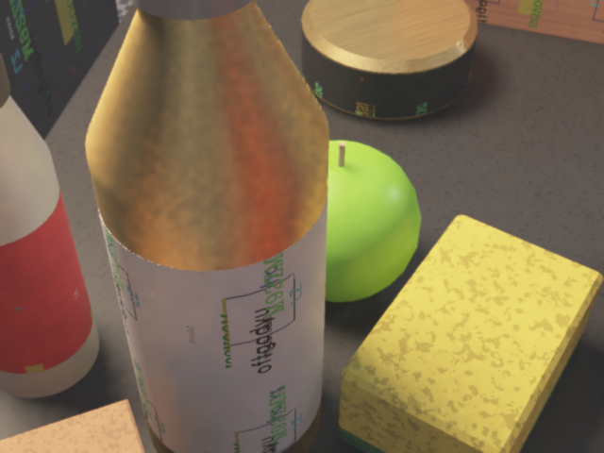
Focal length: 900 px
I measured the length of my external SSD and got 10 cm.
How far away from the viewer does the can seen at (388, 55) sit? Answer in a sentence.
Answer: The scene depth at the can seen at (388, 55) is 41 cm.
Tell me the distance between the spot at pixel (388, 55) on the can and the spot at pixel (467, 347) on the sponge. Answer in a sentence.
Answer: The spot at pixel (388, 55) on the can and the spot at pixel (467, 347) on the sponge are 16.8 cm apart.
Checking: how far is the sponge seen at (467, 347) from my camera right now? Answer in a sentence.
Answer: The camera sees the sponge seen at (467, 347) at a depth of 29.1 cm.
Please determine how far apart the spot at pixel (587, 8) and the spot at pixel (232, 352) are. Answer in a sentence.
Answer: Between the spot at pixel (587, 8) and the spot at pixel (232, 352), the distance is 31.3 cm.
